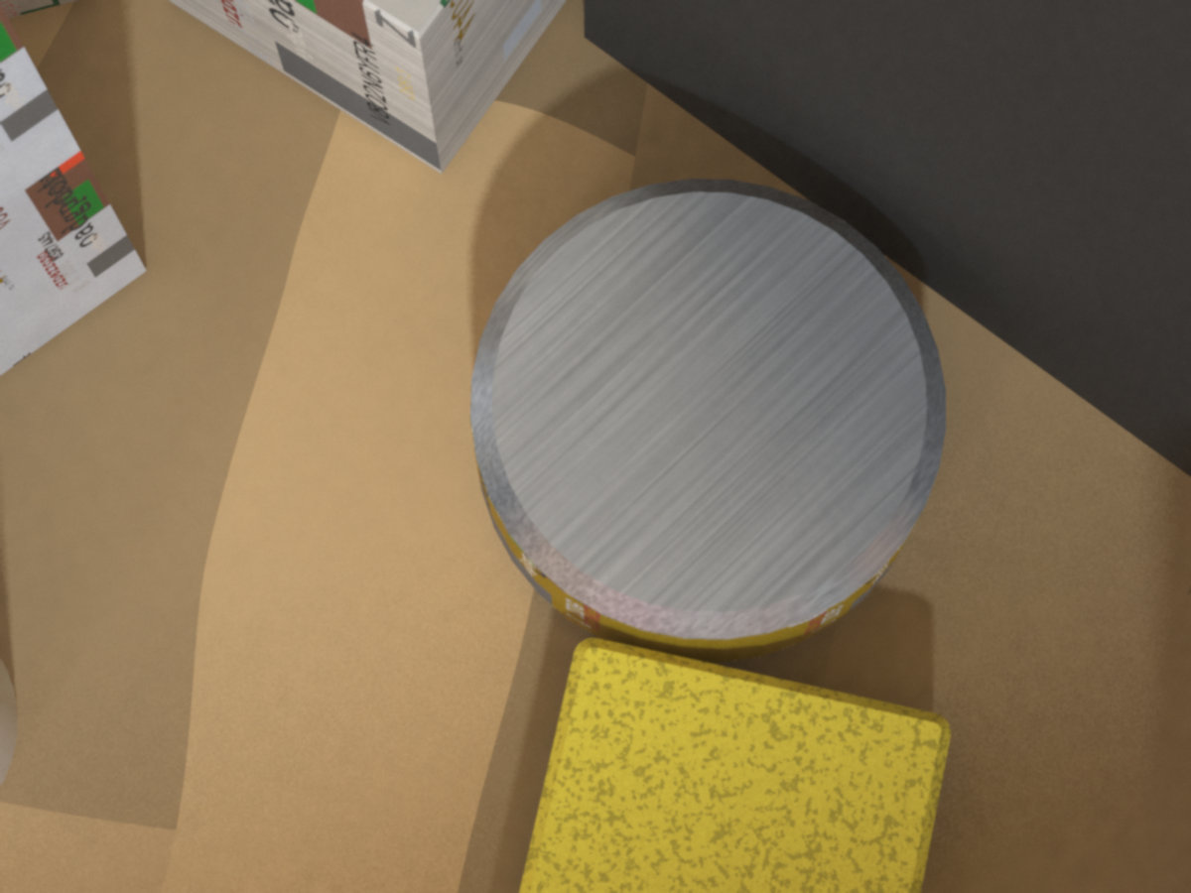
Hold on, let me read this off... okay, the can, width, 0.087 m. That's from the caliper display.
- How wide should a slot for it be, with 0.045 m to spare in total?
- That would be 0.132 m.
